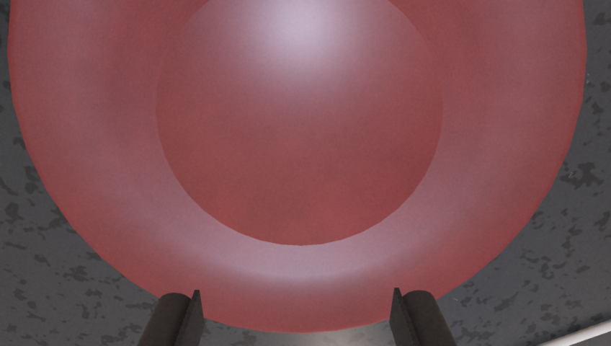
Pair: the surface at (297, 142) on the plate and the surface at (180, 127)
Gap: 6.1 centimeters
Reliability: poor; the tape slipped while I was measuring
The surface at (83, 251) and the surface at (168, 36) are 15.2 centimeters apart.
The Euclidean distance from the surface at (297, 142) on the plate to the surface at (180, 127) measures 6.2 centimeters.
